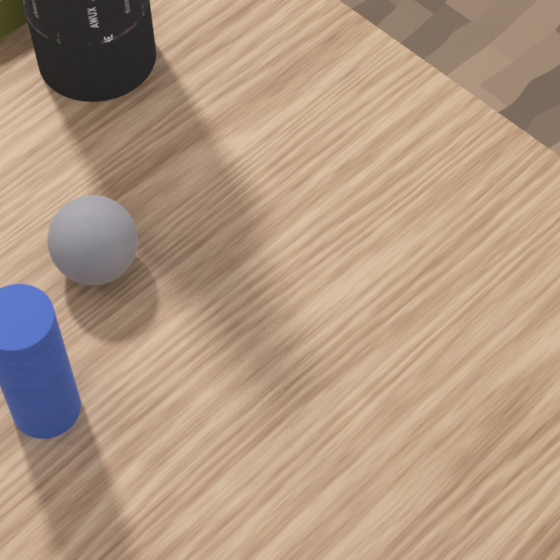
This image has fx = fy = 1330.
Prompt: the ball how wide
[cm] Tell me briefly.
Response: Looks like 3.9 cm.

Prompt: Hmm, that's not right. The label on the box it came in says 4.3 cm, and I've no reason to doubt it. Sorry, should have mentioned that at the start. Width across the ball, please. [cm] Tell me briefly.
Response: 4.3 cm, as you mentioned.

